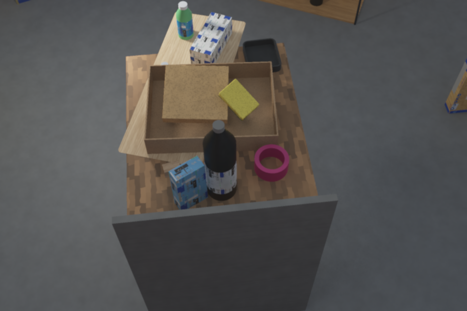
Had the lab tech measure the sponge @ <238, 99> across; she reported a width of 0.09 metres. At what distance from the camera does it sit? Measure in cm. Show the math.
True size ~ 9.0 cm (your figure)
Edge pixels: (229, 108), (247, 91)
Apparent size = sqrt((247 - 229)**2 + (108 - 91)**2) = 25 px
Focal length ~ 560 px
Distance from the camera = focal length * true size / apparent size = 560 * 9.0 / 25 = 201.6 cm
